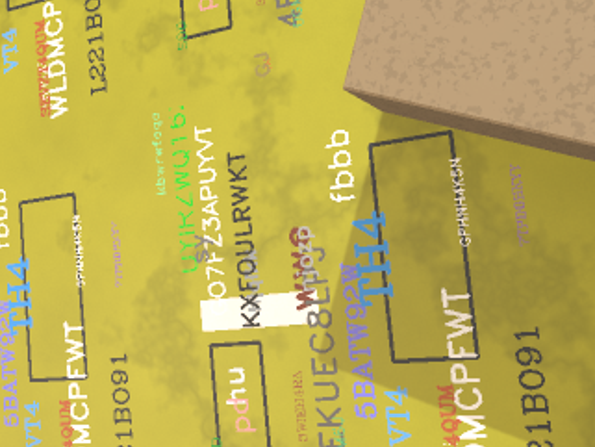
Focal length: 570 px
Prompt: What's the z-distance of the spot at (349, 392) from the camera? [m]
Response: 0.213 metres

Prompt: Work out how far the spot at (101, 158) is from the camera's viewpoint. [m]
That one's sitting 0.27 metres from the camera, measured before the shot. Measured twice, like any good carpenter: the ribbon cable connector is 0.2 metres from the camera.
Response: 0.27 metres

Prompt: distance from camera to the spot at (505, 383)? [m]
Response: 0.189 metres

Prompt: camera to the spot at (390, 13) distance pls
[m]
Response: 0.167 metres

